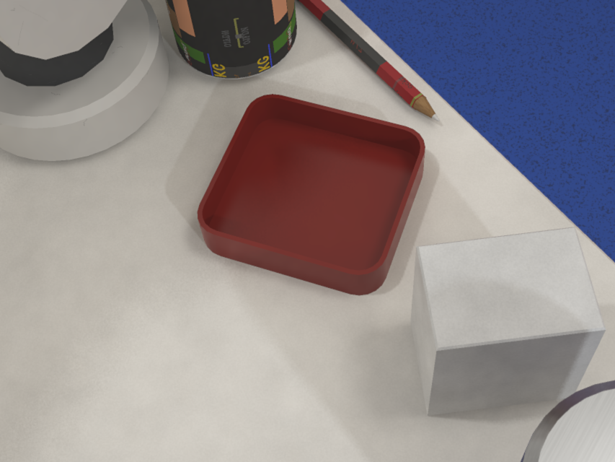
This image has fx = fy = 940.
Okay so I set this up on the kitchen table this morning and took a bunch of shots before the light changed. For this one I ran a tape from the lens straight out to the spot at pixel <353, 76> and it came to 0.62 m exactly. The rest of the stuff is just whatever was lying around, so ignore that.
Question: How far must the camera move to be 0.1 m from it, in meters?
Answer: That would be 0.52 m.

